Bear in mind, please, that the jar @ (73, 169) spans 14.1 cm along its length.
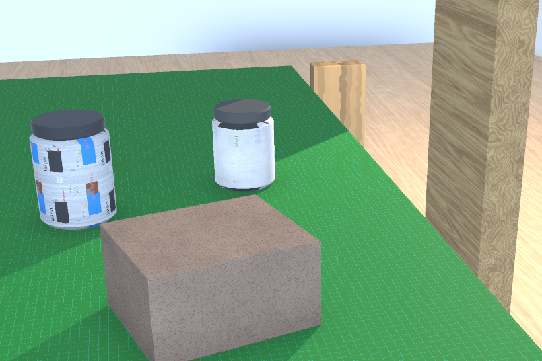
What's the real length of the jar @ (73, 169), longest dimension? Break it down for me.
Physical span ≈ 14.1 cm (as stated)
There's nothing to calculate: the length is 14.1 cm.
